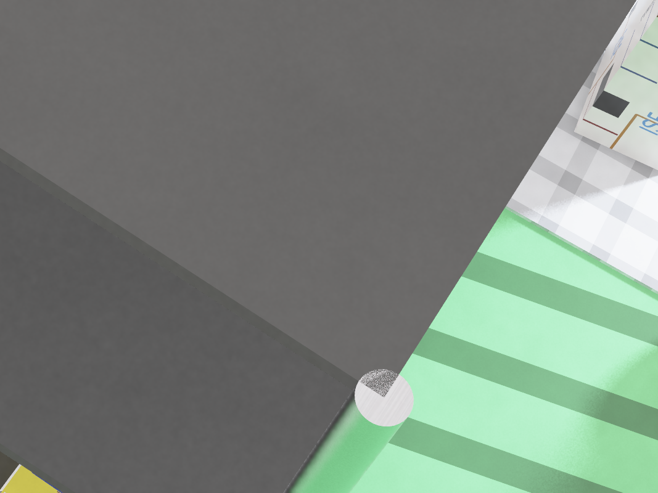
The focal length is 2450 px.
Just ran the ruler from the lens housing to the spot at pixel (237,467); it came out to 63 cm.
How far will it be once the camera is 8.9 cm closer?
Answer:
54.1 cm
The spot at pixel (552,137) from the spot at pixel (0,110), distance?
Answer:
59.4 cm
